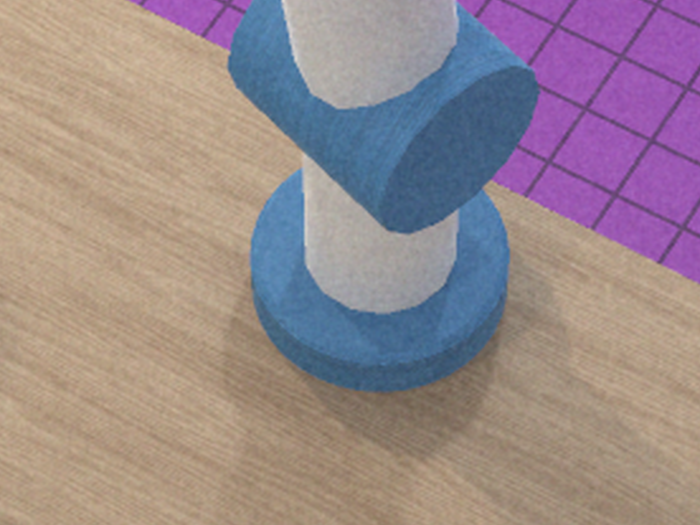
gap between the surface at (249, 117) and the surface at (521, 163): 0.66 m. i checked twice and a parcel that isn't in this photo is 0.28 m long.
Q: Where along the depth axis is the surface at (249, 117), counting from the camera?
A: Depth: 1.46 m.
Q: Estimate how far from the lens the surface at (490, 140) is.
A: It's 1.29 m away.
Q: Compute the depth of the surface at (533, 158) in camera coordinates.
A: Depth: 2.11 m.
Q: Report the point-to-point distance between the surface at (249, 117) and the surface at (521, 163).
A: From what you told me, 0.66 m.
